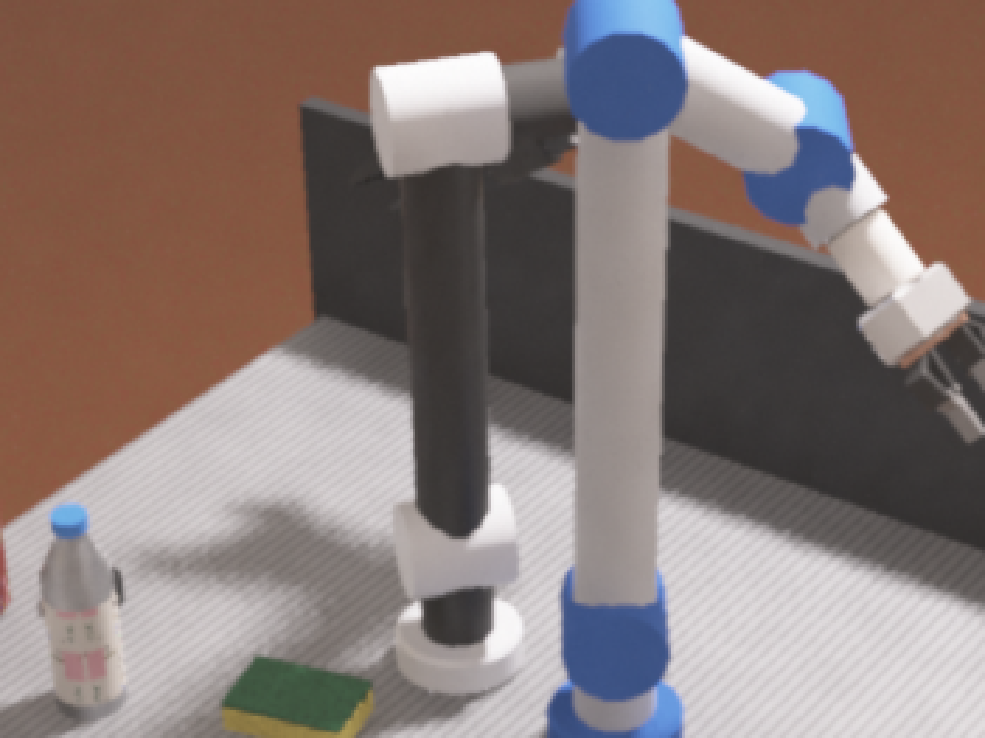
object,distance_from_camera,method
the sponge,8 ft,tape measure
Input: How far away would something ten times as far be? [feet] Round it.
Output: 80 ft
